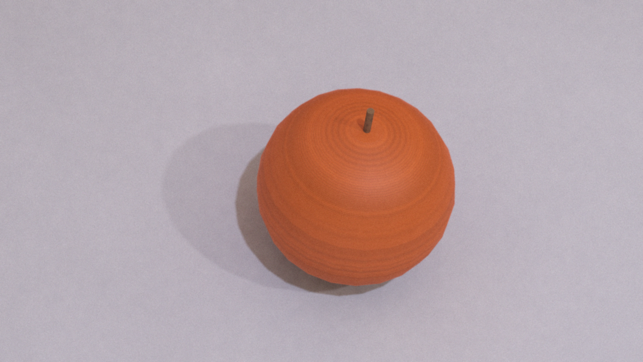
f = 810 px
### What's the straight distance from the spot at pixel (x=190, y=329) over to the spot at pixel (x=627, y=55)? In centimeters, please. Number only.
25

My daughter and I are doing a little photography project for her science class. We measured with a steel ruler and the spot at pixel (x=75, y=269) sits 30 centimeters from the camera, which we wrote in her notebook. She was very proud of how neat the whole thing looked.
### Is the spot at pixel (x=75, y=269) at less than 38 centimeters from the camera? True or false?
true

